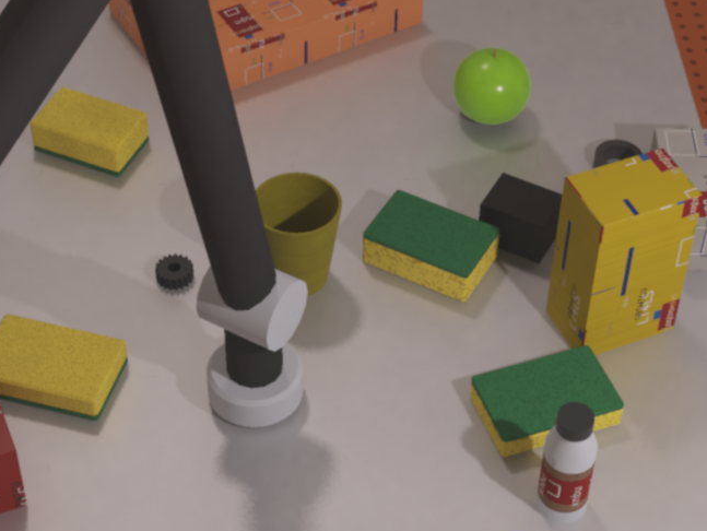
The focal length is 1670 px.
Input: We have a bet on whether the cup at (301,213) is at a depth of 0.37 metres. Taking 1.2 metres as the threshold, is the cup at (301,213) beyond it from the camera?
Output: yes
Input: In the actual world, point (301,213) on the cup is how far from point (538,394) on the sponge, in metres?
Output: That's roughly 0.29 metres.
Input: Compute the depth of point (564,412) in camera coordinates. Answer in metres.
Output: It's roughly 1.32 metres from the lens.
